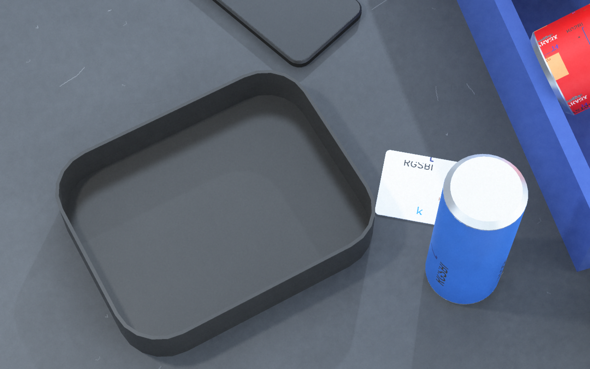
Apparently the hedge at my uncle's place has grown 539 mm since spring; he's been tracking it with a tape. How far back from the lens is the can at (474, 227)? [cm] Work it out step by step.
Actual span ~ 5.2 cm
Edge pixels: (435, 220), (514, 238)
Span in the image = sqrt((514 - 435)**2 + (238 - 220)**2) = 81 px
Focal length ~ 1300 px
Distance from the camera = focal length * actual span / span in the image = 1300 * 5.2 / 81 = 83.5 cm
